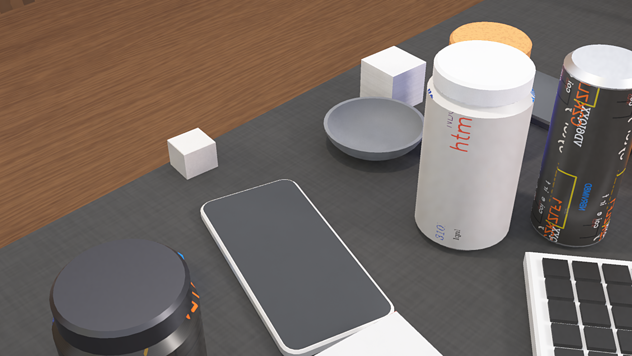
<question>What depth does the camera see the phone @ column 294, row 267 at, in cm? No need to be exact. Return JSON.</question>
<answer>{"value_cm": 50}</answer>
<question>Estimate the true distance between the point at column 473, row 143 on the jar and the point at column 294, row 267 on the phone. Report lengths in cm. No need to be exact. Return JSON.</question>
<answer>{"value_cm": 14}</answer>
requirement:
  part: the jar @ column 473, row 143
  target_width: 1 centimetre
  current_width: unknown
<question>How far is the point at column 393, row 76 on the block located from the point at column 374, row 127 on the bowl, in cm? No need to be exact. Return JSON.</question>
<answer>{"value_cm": 5}</answer>
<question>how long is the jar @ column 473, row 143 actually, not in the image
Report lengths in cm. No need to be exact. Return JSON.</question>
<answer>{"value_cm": 14}</answer>
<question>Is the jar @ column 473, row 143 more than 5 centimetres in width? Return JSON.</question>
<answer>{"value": true}</answer>
